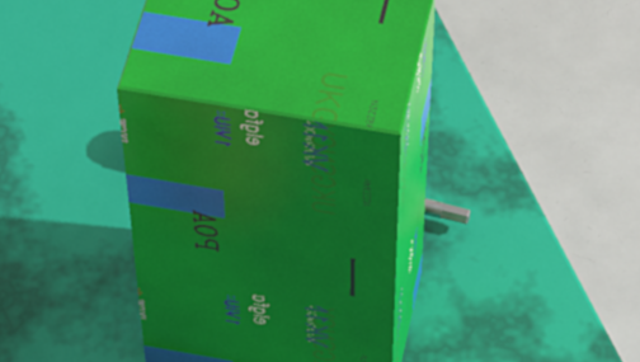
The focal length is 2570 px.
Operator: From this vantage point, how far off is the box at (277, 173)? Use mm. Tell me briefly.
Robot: Maybe 805 mm.
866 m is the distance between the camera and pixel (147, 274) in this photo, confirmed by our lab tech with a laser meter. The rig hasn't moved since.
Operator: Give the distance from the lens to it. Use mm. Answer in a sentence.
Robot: I think there's been a mix-up: it looks like 866 mm, not 866 m.
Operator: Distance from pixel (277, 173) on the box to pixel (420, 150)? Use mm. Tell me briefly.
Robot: Approximately 67 mm.
